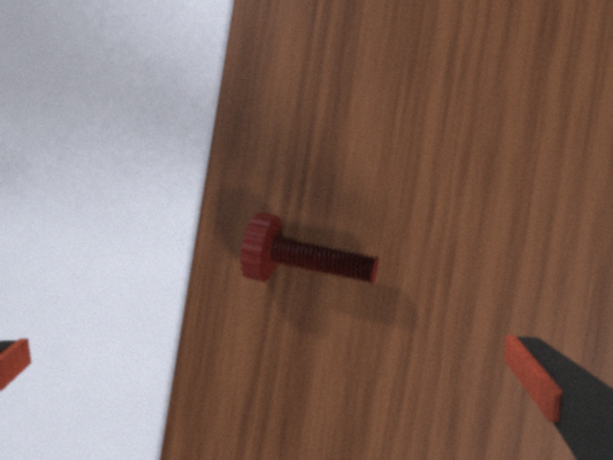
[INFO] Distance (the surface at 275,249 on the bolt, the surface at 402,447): 0.066 metres
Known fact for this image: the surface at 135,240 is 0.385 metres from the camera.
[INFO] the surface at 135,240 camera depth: 0.385 metres
